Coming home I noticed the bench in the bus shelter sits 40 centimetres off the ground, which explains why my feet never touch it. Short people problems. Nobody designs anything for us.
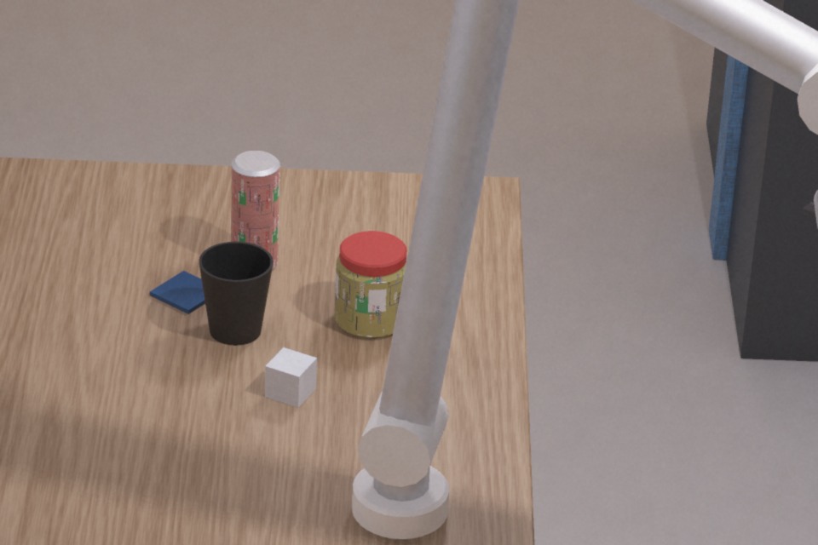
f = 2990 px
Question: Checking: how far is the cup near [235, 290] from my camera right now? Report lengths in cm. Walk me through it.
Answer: Actual span ≈ 6.8 cm
Edge pixels: (204, 293), (267, 293)
Apparent span = 267 − 204 = 63 px
Depth = focal length × actual span ÷ apparent span = 2990 × 6.8 ÷ 63 = 322.7 cm
